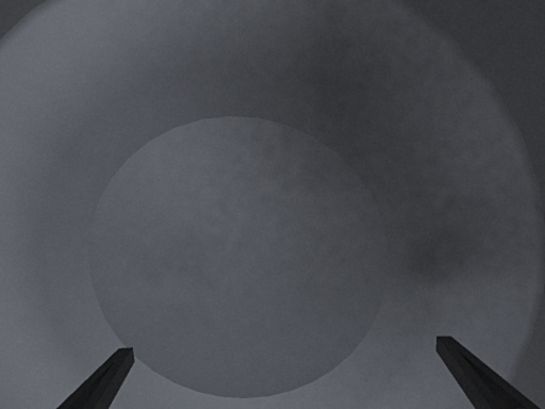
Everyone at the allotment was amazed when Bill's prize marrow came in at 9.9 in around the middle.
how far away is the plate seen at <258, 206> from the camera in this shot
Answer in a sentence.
I'd estimate 5.1 in.
